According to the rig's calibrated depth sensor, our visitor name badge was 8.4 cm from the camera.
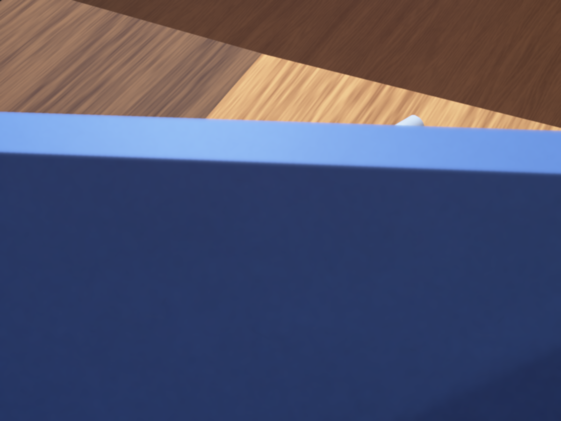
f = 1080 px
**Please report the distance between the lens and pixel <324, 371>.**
Roughly 24.6 cm.

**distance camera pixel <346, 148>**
It's 20.8 cm away.

